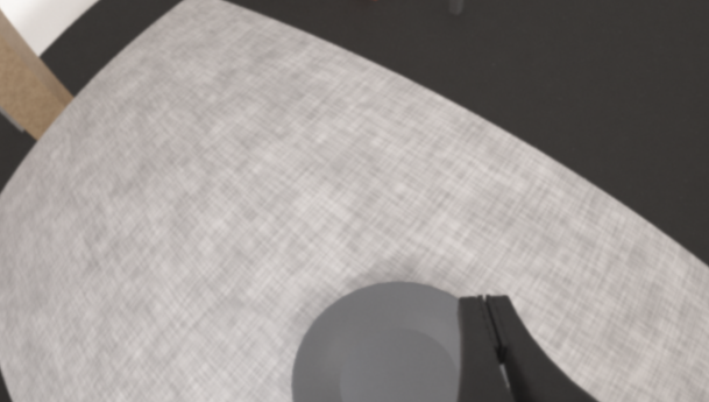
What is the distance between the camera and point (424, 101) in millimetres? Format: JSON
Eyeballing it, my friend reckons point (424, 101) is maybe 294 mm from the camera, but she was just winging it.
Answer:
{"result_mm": 431}
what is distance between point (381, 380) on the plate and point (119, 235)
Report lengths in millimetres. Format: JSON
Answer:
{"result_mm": 376}
